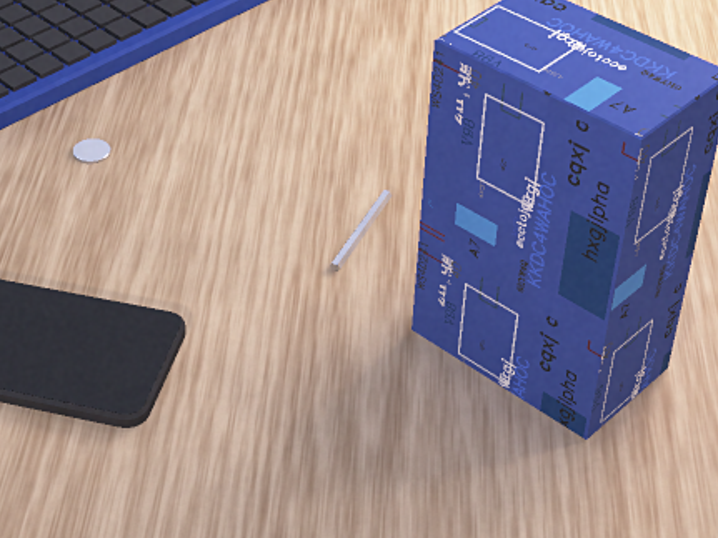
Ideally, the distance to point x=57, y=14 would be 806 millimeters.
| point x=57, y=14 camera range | 891 millimeters |
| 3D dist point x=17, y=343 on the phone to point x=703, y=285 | 325 millimeters |
